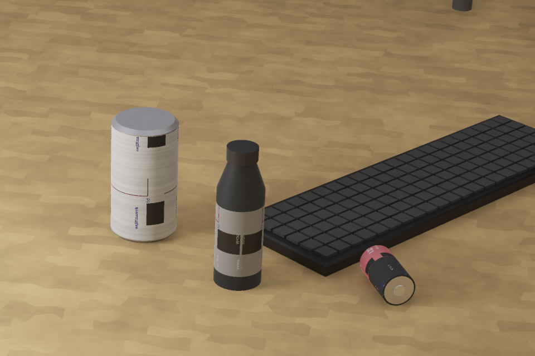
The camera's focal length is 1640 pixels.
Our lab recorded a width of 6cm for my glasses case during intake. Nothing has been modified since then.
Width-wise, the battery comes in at 3cm.
